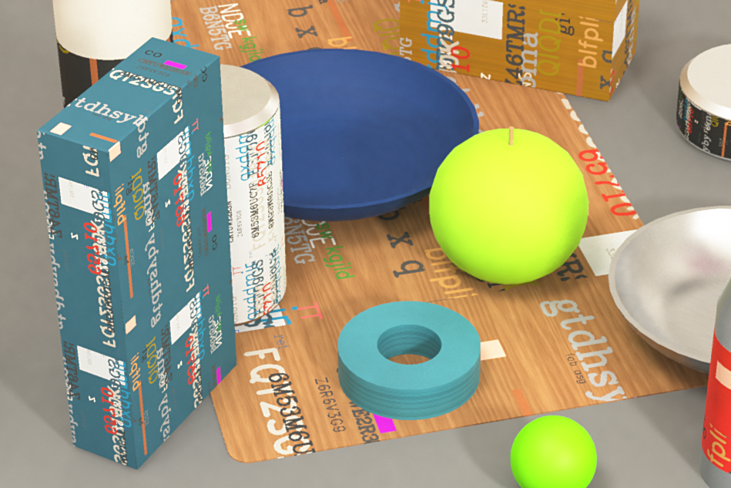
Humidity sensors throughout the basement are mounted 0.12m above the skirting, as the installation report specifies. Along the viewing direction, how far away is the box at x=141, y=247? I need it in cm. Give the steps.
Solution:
True size: about 19.2 cm
Endpoints: (126, 58), (148, 458)
Size in the image = sqrt((148 - 126)^2 + (458 - 58)^2) = 401 px
Focal length: about 2180 px
Depth = focal length * true size / size in the image = 2180 * 19.2 / 401 = 104.4 cm
